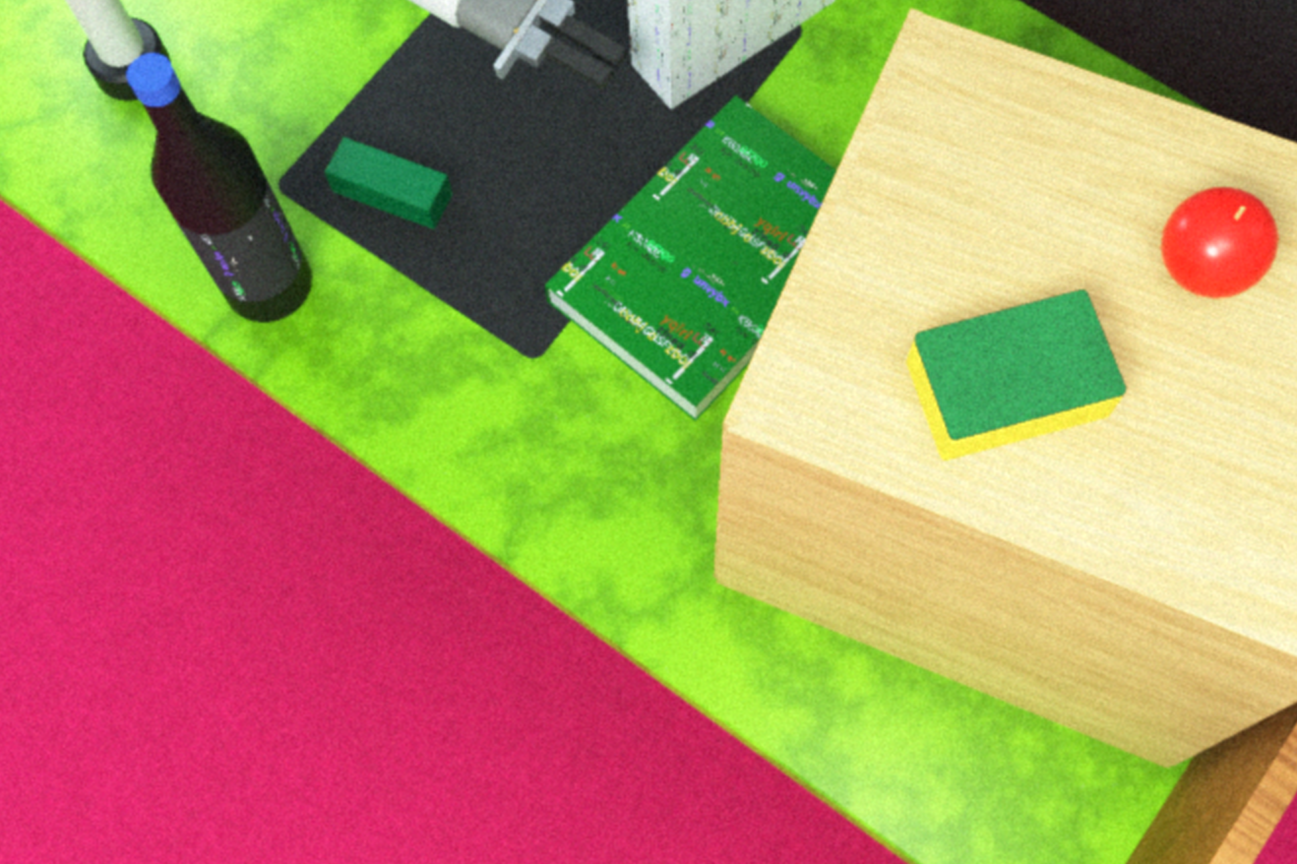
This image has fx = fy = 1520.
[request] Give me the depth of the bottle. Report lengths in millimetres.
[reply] 1101
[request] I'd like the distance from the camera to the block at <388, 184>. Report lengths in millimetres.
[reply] 1278
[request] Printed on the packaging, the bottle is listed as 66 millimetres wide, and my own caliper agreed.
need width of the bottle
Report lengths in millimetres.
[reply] 66
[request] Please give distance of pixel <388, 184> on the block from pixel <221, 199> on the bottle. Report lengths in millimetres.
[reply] 186
